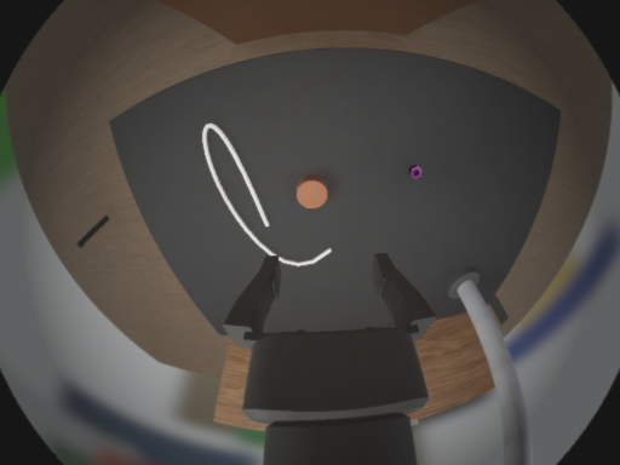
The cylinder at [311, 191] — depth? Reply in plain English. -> It's about 25.6 cm away.
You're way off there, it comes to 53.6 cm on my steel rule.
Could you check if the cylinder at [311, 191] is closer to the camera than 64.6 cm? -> yes
